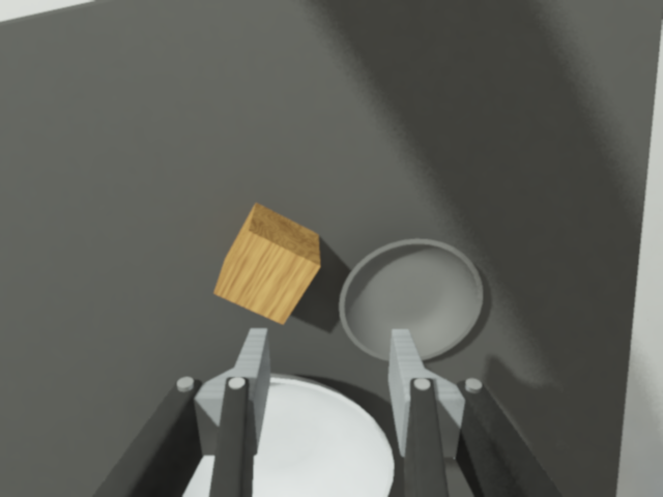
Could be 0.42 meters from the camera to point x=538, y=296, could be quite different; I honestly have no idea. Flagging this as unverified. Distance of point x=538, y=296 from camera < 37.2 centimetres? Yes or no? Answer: Yes
